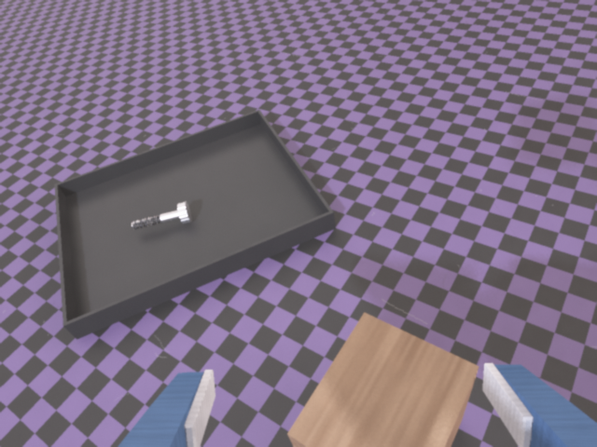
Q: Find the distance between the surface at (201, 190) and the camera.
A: It's 33.5 centimeters away.
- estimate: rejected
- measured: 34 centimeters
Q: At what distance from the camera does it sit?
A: From what you told me, 34 centimeters.
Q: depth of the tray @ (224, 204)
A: Depth: 32.6 centimeters.
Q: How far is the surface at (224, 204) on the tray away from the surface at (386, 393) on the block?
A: I get 19.6 centimeters.
